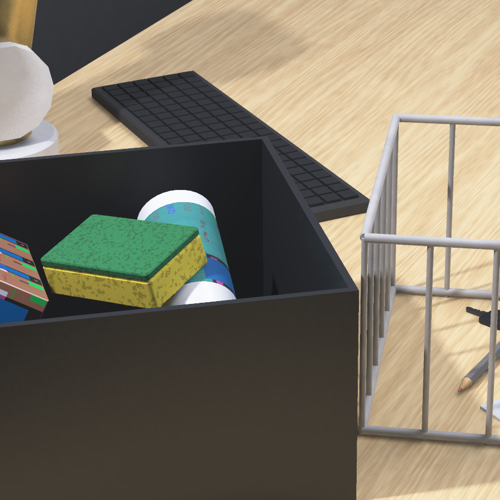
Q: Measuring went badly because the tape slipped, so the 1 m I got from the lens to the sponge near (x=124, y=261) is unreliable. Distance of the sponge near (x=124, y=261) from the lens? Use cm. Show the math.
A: True size ≈ 11.8 cm
Endpoints: (48, 252), (197, 271)
Apparent size = √((197 - 48)² + (271 - 252)²) = 150 px
Focal length ≈ 1820 px
Distance from the camera = focal length · true size / apparent size = 1820 · 11.8 / 150 = 143.2 cm
